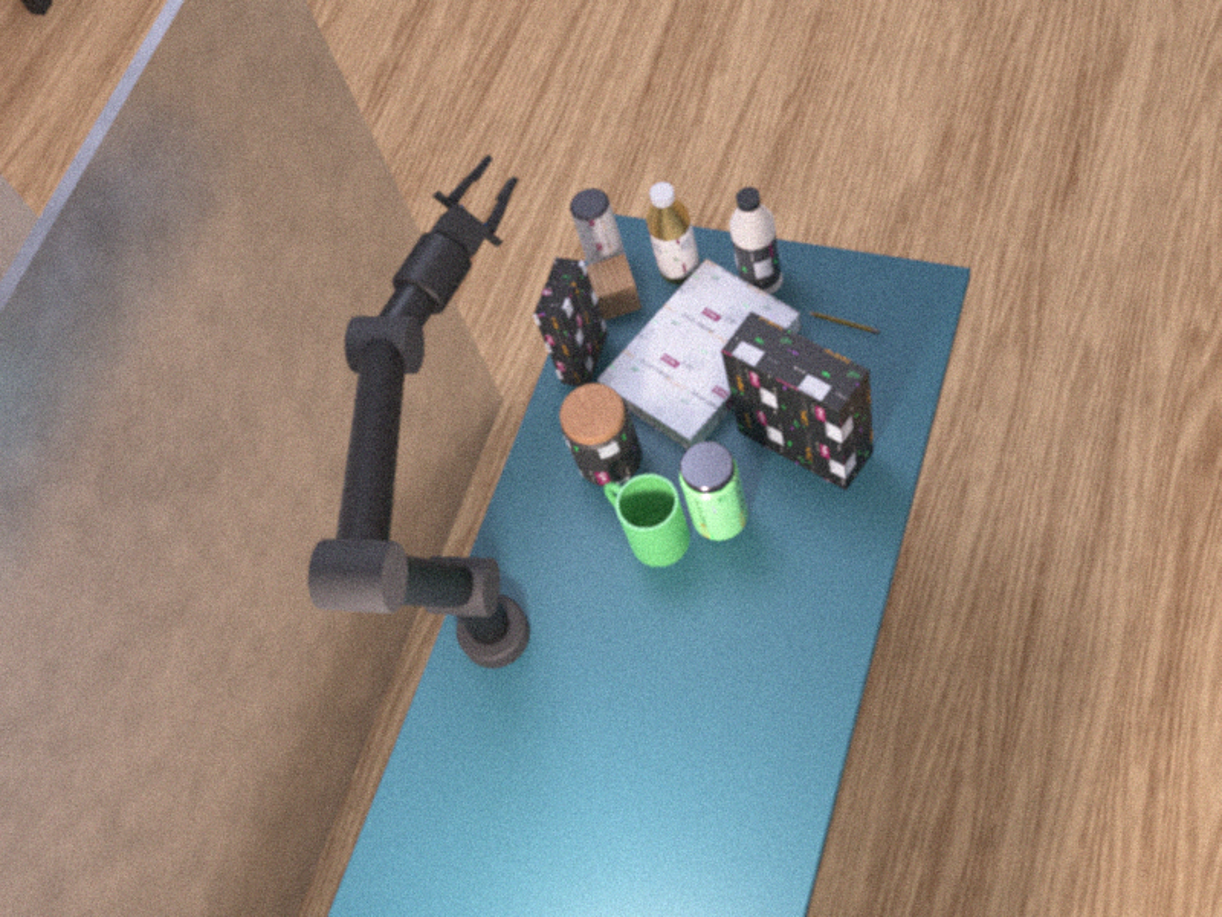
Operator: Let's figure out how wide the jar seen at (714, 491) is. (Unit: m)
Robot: Around 0.06 meters
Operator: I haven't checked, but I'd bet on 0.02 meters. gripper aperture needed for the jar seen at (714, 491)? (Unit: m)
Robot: Around 0.06 meters
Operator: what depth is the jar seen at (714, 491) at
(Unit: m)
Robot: Around 1.62 meters
